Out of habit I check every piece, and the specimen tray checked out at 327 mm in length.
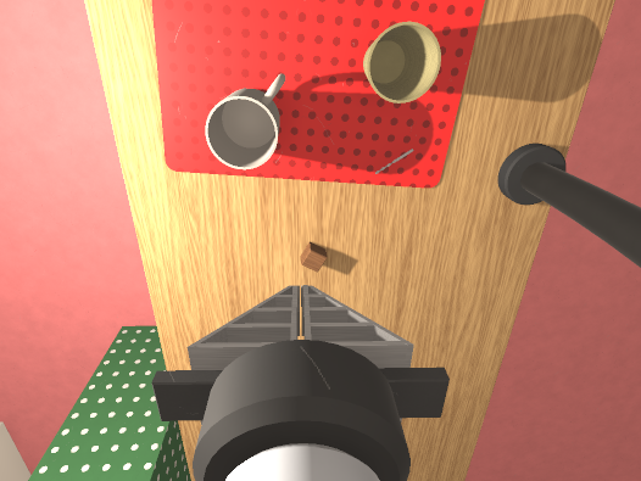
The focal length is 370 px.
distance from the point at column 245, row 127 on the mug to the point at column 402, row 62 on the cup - 226 mm
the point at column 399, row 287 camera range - 663 mm
